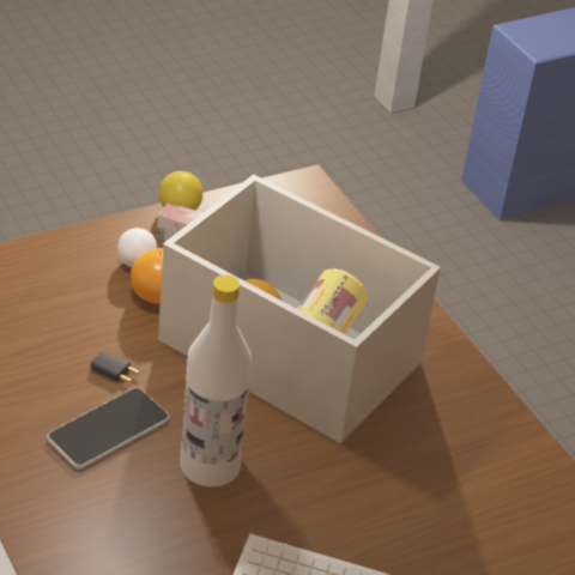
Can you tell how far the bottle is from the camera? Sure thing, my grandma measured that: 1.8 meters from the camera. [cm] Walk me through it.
Distance = 180.0 cm (from the question)
No estimate is needed, so the answer is 180.0 cm.
